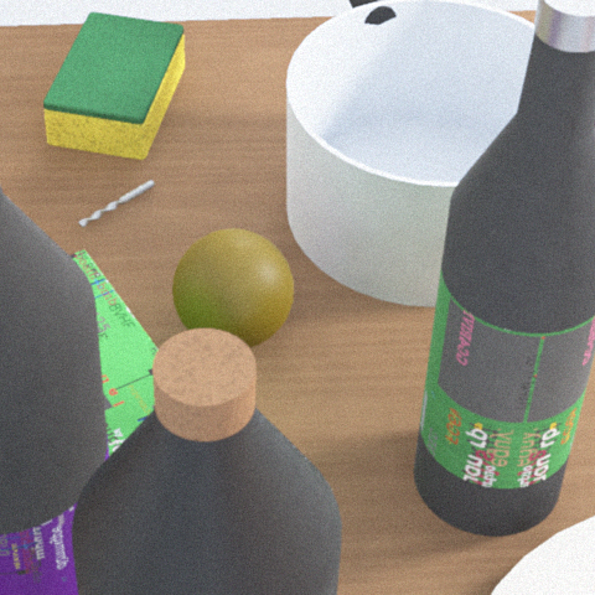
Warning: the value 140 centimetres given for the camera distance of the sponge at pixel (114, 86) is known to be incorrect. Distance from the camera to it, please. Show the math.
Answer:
Actual size ≈ 7.5 cm
Opposite edges: (57, 74), (172, 94)
Apparent size = √((172 − 57)² + (94 − 74)²) = 117 px
Focal length ≈ 1580 px
Distance from the camera = focal length × actual size ÷ apparent size = 1580 × 7.5 ÷ 117 = 101.3 cm
